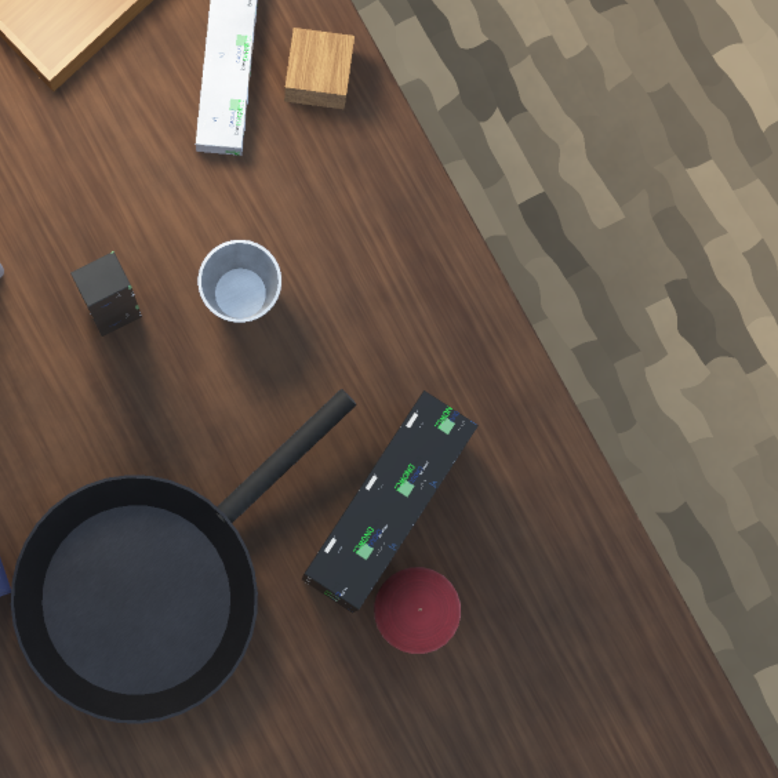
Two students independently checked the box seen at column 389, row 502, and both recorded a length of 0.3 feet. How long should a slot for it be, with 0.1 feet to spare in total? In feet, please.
0.4
